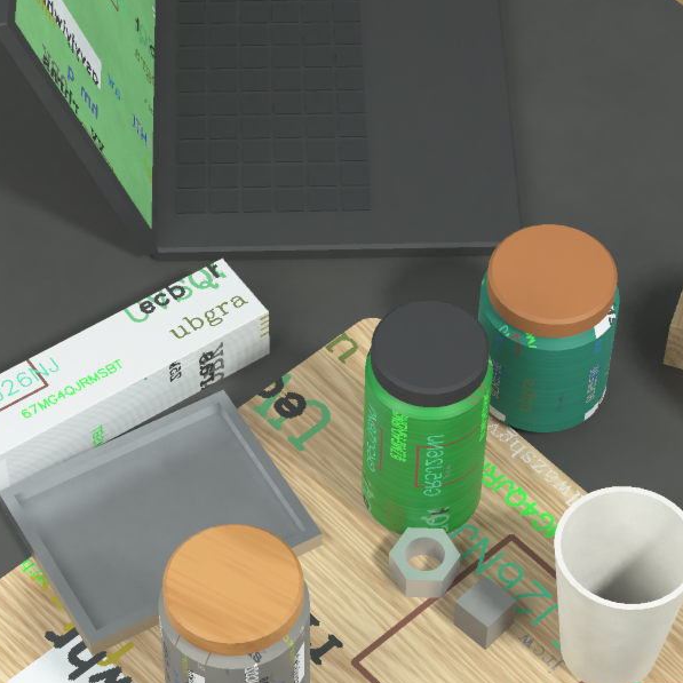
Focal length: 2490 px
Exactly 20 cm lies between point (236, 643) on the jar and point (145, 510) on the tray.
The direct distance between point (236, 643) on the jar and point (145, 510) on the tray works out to 20 cm.
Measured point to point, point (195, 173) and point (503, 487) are 26 cm apart.
